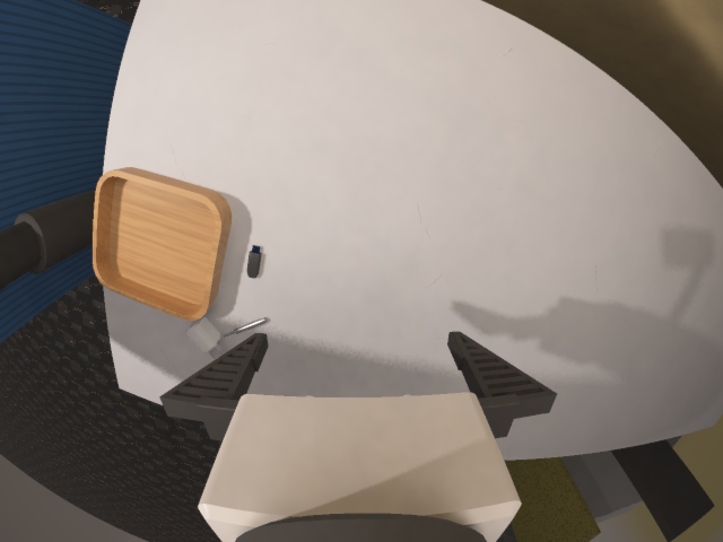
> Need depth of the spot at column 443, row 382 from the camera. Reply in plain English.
It's roughly 396 millimetres from the lens.
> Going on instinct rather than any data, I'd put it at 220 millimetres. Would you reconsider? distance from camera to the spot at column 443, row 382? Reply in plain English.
Maybe 396 millimetres.
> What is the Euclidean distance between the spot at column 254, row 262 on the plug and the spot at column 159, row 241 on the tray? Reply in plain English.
About 115 millimetres.
